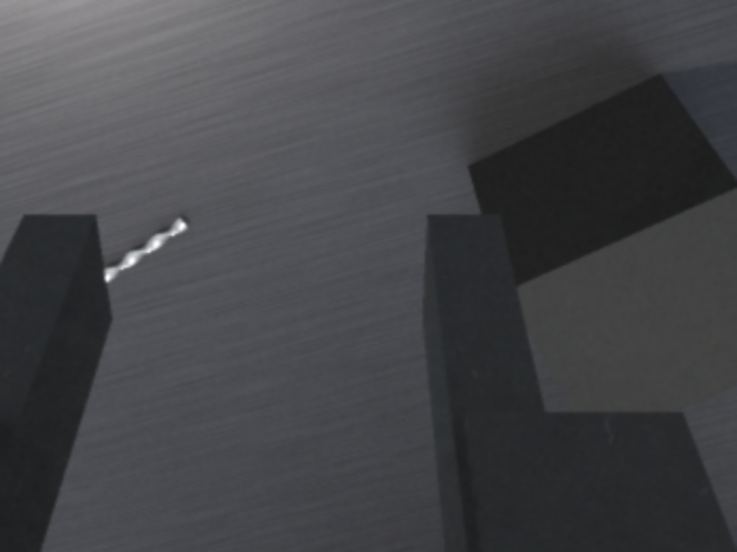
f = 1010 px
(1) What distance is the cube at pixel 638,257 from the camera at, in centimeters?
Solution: 21 centimetres
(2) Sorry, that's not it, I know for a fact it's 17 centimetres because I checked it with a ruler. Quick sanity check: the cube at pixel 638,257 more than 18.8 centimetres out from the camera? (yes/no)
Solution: no
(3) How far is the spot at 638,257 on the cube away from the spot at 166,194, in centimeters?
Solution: 9.4 centimetres
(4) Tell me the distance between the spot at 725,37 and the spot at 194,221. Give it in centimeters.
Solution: 11.1 centimetres
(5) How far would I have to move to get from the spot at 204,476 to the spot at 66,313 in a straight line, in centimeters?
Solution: 17.8 centimetres
